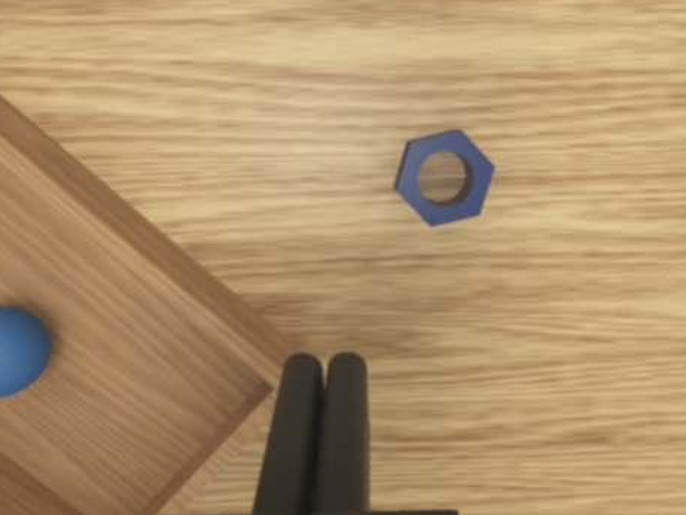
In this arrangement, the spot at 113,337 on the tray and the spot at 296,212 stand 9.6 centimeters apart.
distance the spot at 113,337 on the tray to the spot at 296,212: 9.6 centimeters
